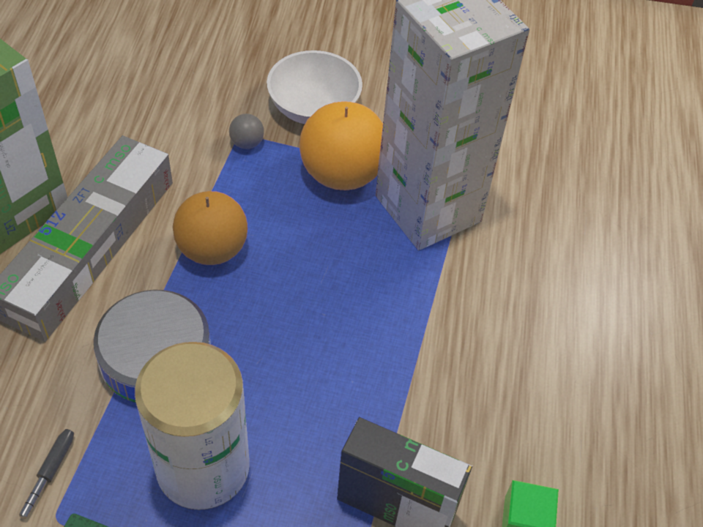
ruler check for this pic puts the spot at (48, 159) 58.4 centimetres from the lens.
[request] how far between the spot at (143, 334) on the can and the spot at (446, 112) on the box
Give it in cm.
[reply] roughly 20.6 centimetres
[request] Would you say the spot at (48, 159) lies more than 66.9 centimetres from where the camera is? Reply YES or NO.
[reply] NO
